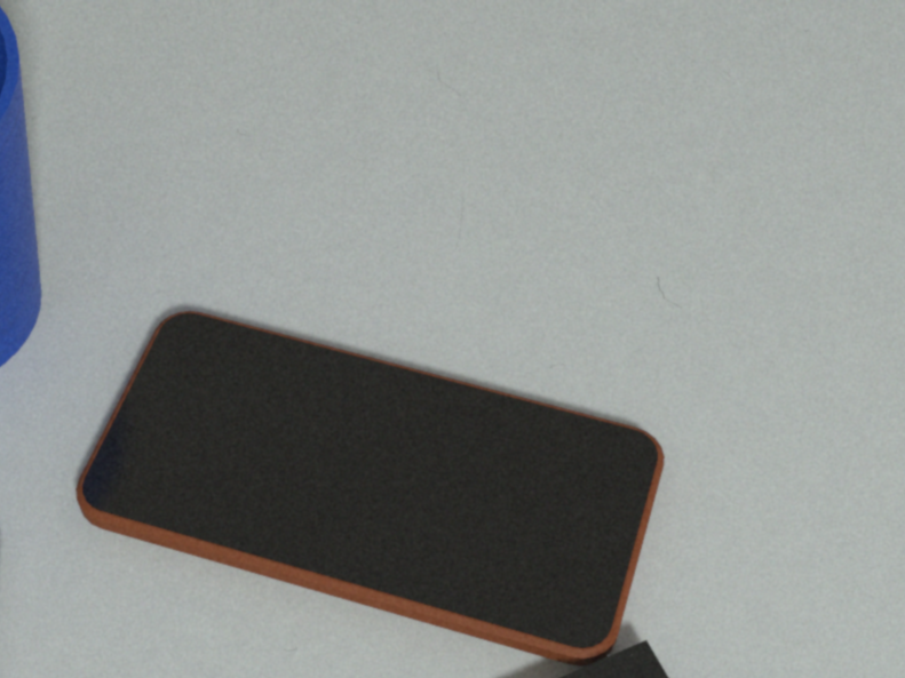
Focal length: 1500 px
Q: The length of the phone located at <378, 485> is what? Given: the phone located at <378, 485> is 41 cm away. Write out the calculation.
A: Distance from the camera = 41.0 cm, as given
Opposite edges: (115, 406), (639, 556)
Span in pixels = √((639 − 115)² + (556 − 406)²) = 545 px
Physical span = distance from the camera × span in pixels / focal length = 41.0 × 545 / 1500 = 14.9 cm
